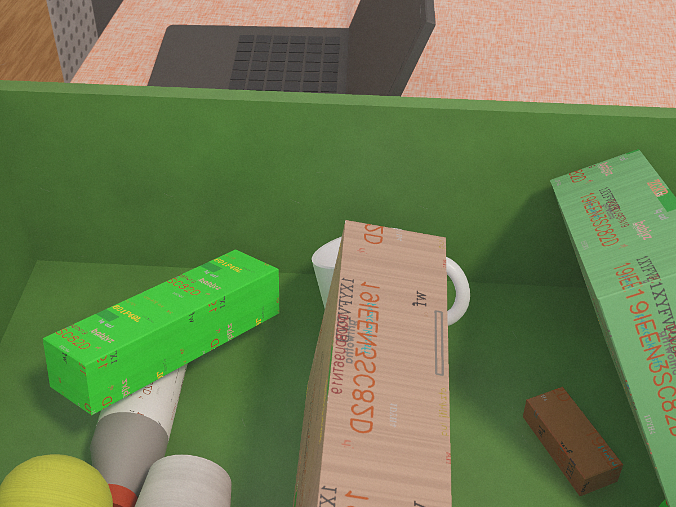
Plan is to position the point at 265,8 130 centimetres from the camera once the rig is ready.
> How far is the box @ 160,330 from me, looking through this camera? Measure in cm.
61.2
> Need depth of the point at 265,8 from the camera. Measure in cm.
113.2
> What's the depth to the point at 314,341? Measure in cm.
73.3
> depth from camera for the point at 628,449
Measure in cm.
66
